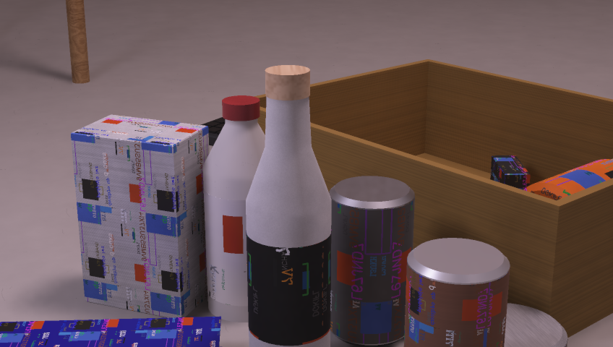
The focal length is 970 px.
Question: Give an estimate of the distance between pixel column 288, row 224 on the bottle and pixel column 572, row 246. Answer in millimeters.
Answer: 235mm

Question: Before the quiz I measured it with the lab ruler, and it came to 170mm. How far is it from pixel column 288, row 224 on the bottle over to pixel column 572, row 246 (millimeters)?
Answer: 170mm

